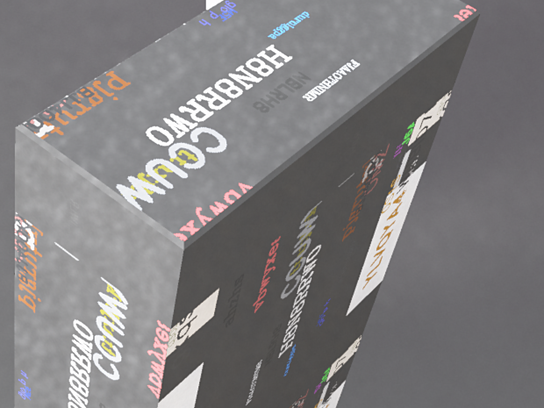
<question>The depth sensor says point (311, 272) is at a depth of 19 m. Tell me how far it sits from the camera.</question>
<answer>About 0.251 m, going by the photo. Is 19 m a typo?</answer>
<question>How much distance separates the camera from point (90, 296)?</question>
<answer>roughly 0.213 m</answer>
